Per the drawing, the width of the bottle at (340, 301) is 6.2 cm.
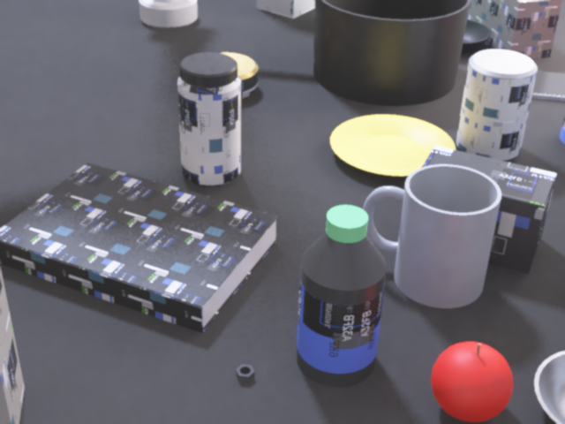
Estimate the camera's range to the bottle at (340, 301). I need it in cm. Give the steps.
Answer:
Actual size = 6.2 cm (given)
Endpoints: (299, 291), (383, 300)
Apparent size = sqrt((383 - 299)^2 + (300 - 291)^2) = 84 px
Focal length: about 840 px
Distance = focal length * actual size / apparent size = 840 * 6.2 / 84 = 62.0 cm
